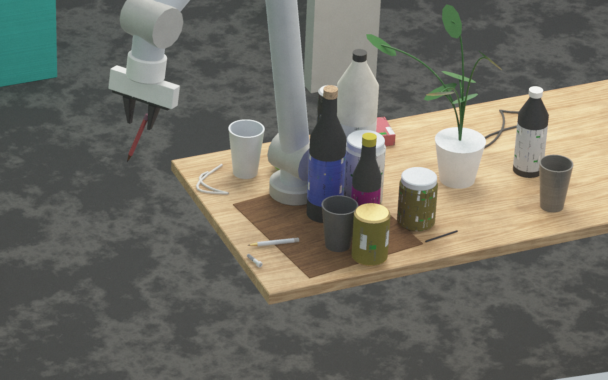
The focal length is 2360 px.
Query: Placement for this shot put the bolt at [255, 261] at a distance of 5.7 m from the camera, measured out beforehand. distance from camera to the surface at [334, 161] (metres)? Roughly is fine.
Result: 5.8 m from the camera.
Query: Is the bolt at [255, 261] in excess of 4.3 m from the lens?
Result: yes
